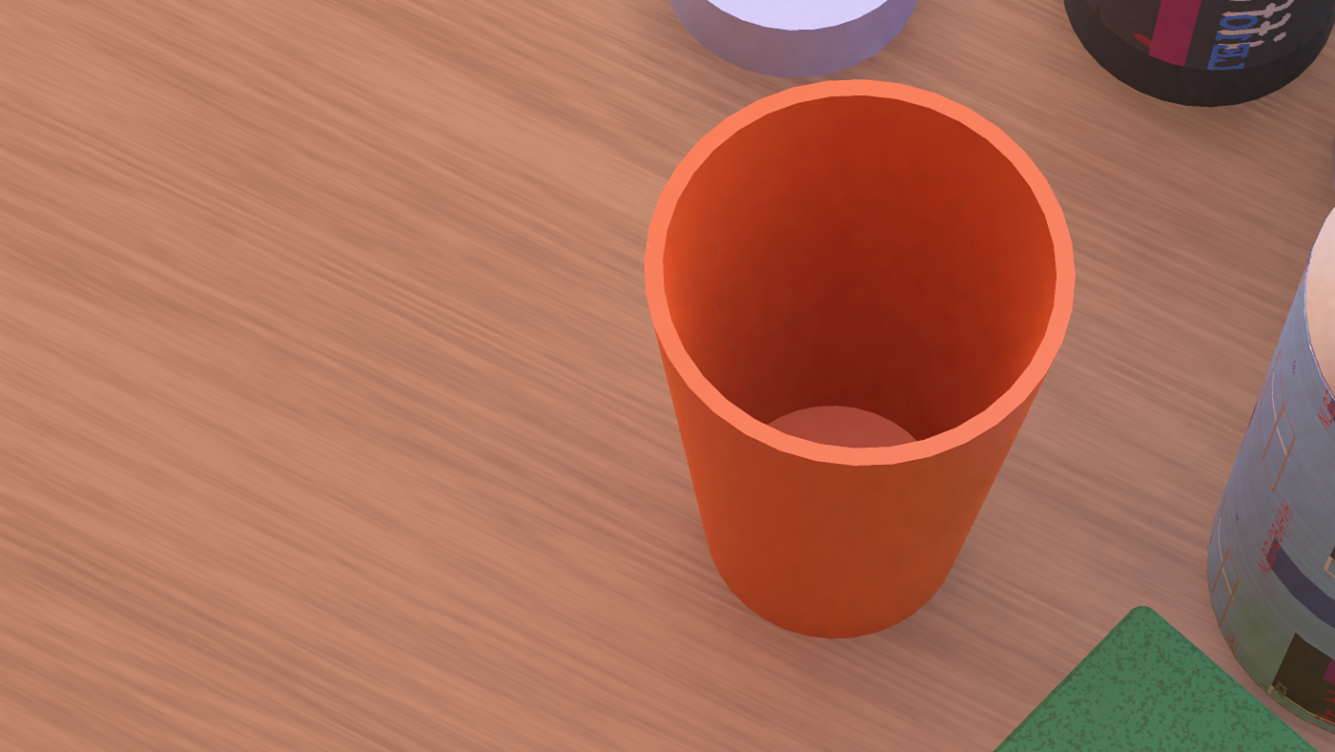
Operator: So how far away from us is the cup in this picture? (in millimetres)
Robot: ~652 mm
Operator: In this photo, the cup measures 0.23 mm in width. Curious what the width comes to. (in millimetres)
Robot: 0.23 mm can't be right. It looks like about 67 mm.
